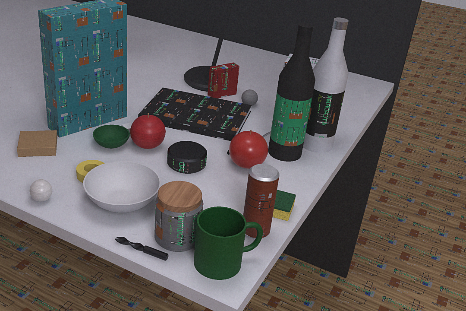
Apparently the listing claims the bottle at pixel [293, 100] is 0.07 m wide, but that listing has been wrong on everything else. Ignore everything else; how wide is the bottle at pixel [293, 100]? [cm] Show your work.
Distance from the camera ≈ 121.8 cm
Edge pixels: (277, 88), (312, 95)
Apparent size = √((312 - 277)² + (95 - 88)²) = 36 px
Focal length ≈ 580 px
Real size = distance from the camera · apparent size / focal length = 121.8 · 36 / 580 = 7.6 cm
